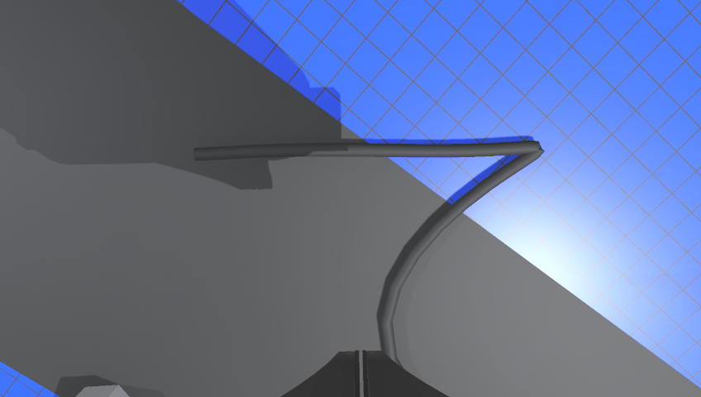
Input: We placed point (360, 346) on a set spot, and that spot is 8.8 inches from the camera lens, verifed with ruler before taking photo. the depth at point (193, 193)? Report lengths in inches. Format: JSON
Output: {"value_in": 8.1}
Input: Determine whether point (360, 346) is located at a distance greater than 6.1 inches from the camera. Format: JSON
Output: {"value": true}
